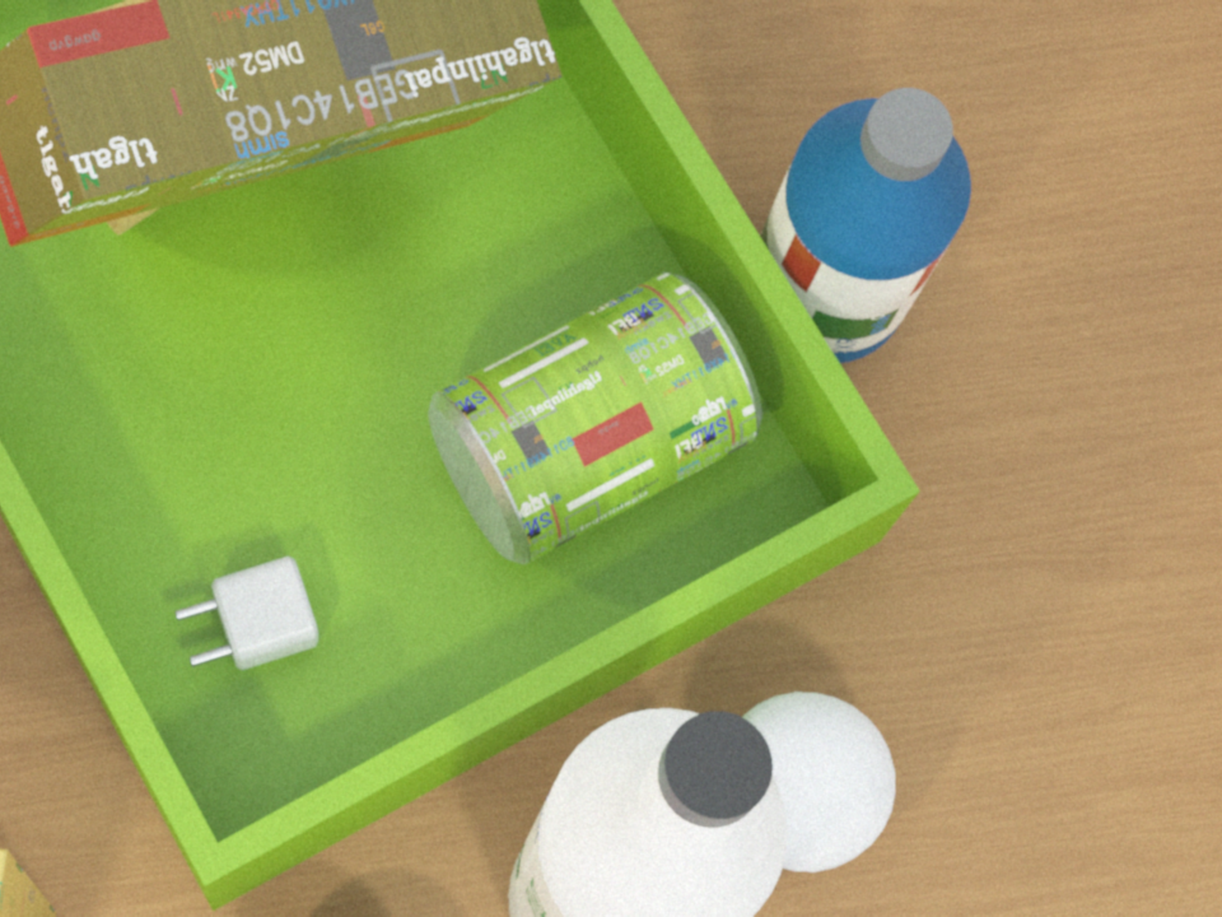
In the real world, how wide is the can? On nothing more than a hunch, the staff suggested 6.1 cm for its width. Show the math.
Distance from the camera ≈ 102.7 cm
Edge pixels: (551, 331), (643, 500)
Span in the image = √((643 - 551)² + (500 - 331)²) = 192 px
Focal length ≈ 2710 px
Real span = distance from the camera × span in the image / focal length = 102.7 × 192 / 2710 = 7.3 cm
